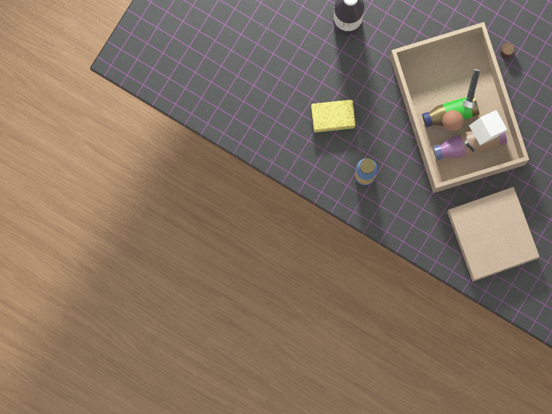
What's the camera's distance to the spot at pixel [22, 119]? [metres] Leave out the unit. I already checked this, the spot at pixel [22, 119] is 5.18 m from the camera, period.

5.18

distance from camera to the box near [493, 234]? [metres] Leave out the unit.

4.48

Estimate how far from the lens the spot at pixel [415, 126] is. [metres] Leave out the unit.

4.48

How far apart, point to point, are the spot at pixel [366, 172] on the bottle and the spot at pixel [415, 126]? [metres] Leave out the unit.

0.16

